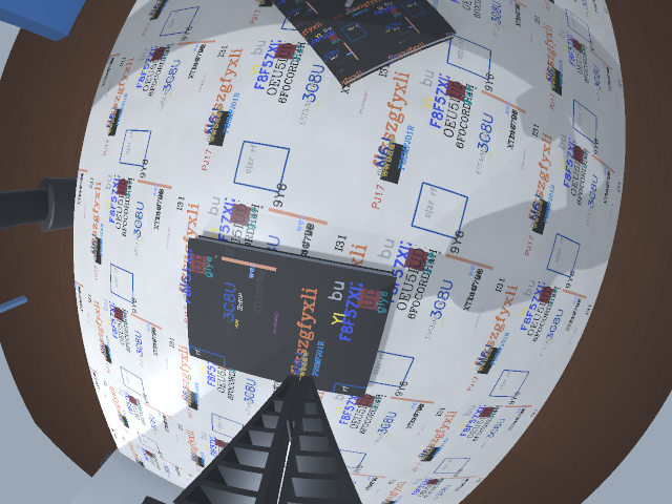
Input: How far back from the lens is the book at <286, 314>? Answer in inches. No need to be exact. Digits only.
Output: 10
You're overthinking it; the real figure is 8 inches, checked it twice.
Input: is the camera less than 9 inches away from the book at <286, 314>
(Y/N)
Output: Y
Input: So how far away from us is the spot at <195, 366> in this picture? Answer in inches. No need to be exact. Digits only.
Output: 9
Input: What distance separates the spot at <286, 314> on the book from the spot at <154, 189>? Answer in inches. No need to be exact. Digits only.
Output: 7
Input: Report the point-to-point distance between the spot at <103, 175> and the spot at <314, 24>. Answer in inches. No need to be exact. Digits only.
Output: 10
